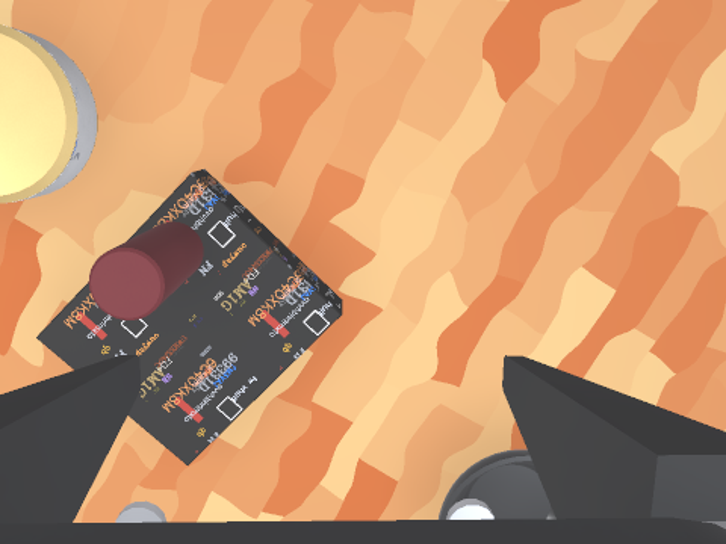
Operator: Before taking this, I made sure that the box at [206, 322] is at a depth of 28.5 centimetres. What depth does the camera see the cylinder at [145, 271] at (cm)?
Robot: 21.5 centimetres
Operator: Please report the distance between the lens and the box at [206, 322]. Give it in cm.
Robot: 28.5 centimetres
